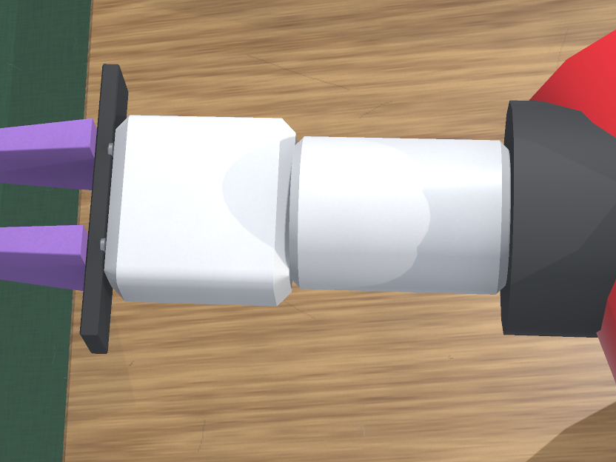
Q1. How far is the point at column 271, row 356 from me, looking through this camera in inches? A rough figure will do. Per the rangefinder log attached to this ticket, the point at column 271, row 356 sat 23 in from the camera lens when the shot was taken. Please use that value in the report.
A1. It's 23 in.

